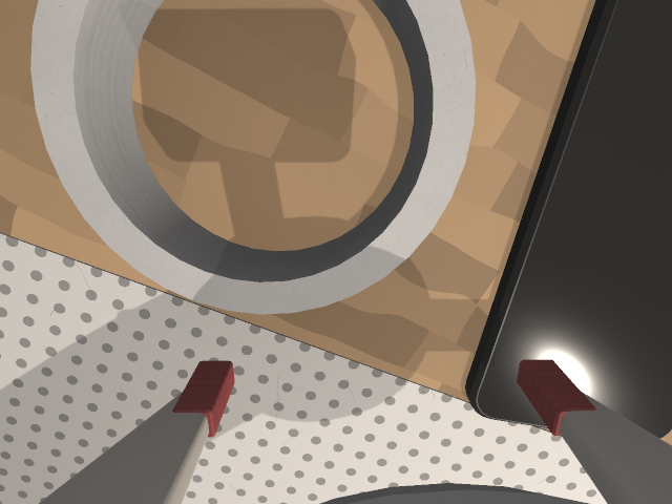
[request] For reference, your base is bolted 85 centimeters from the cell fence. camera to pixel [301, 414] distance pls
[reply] 13.7 centimeters or so.
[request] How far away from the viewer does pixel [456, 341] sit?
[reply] It's roughly 12.7 centimeters from the lens.
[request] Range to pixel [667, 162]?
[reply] The depth is 10 centimeters.
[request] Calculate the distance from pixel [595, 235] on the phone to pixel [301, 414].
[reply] Just about 10.7 centimeters.
